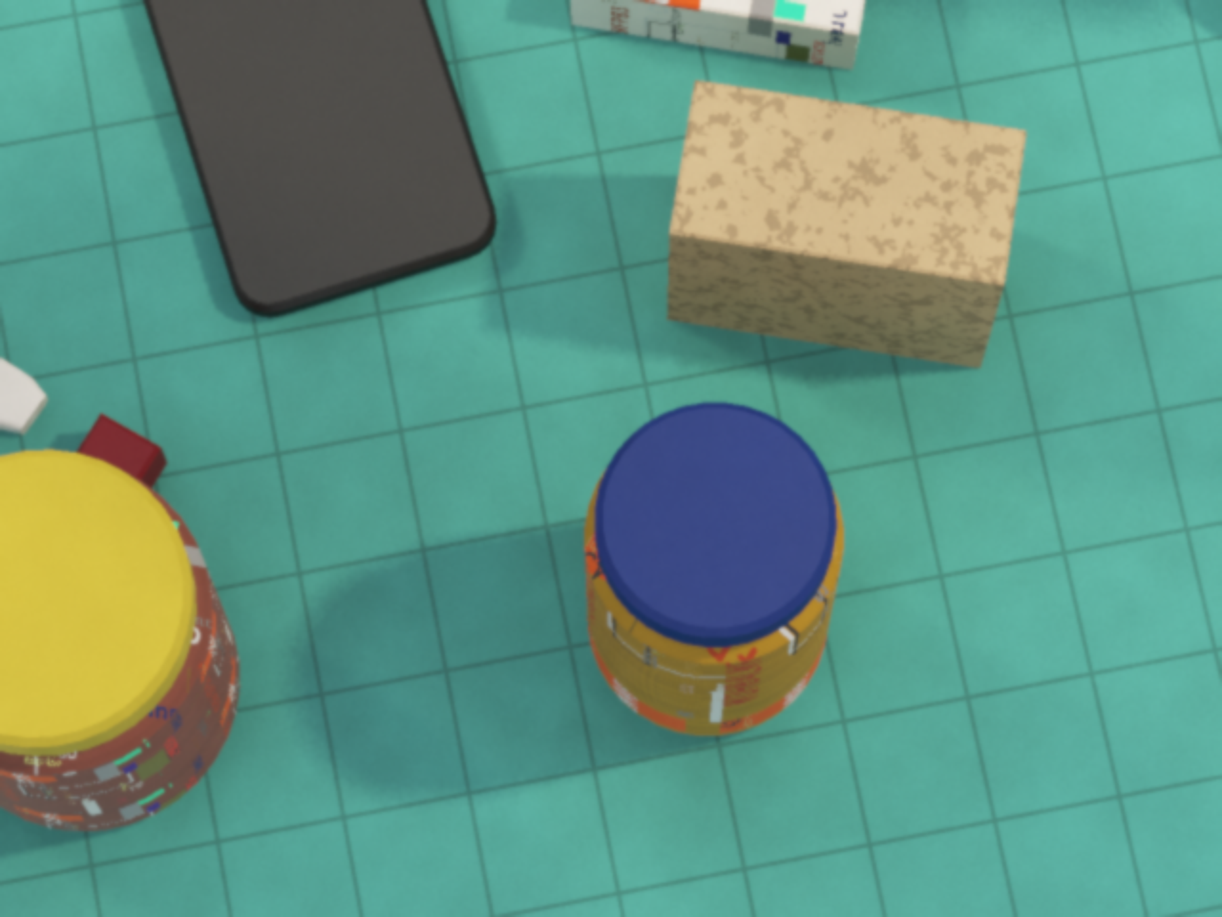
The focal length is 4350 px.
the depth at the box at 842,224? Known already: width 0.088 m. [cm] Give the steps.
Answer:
Actual span = 8.8 cm (your figure)
Edges: (676, 199), (1009, 250)
Span in the image = sqrt((1009 - 676)^2 + (250 - 199)^2) = 337 px
Distance = focal length * actual span / span in the image = 4350 * 8.8 / 337 = 113.6 cm
